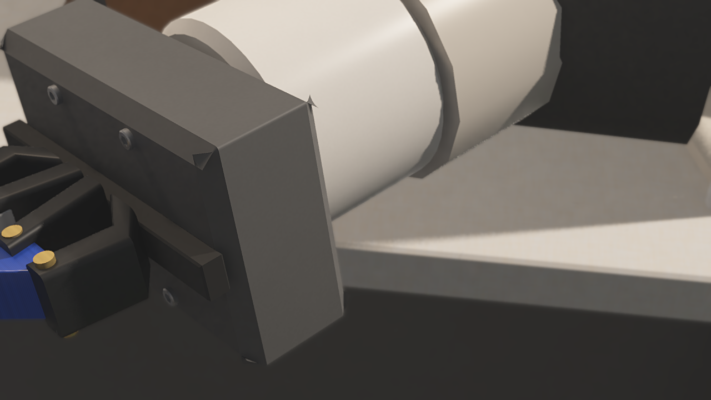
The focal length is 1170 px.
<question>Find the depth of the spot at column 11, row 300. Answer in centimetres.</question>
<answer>25.5 cm</answer>
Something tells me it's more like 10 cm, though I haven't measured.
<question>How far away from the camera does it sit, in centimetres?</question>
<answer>25.5 cm</answer>
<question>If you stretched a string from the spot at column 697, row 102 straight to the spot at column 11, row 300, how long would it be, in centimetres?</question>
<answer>19.1 cm</answer>
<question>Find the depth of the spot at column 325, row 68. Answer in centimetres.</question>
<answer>28 cm</answer>
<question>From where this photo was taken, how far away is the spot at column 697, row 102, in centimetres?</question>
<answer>32.5 cm</answer>
